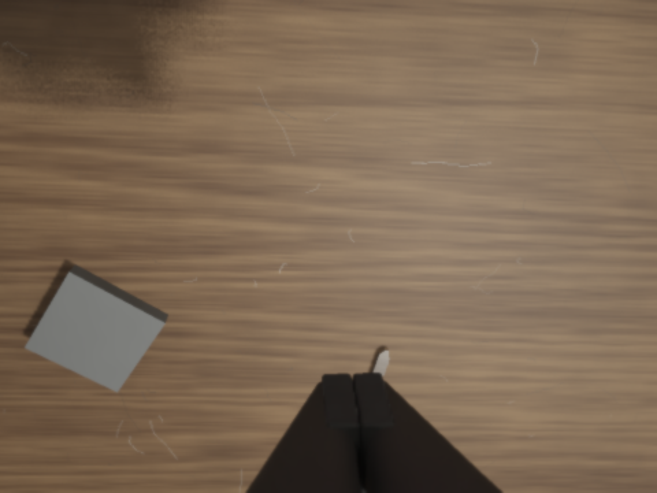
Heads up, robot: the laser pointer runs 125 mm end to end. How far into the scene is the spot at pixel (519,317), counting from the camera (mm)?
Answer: 266
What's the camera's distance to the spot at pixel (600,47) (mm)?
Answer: 216
